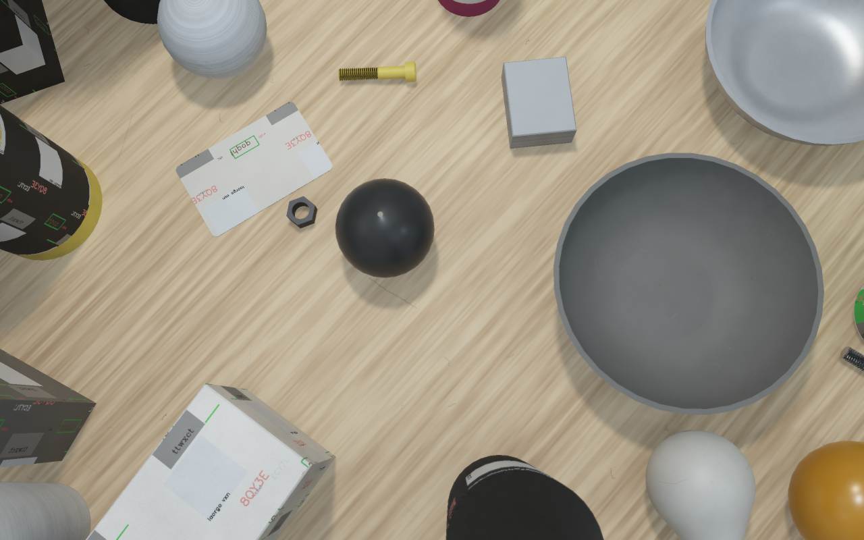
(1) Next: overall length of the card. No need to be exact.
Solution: About 9 cm.
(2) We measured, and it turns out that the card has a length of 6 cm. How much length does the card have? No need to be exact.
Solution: 6 cm.
